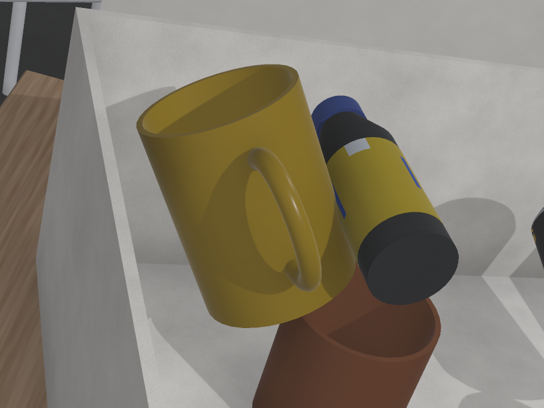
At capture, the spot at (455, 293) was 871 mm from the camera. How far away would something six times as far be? 5226 mm
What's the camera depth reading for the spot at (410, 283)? 584 mm
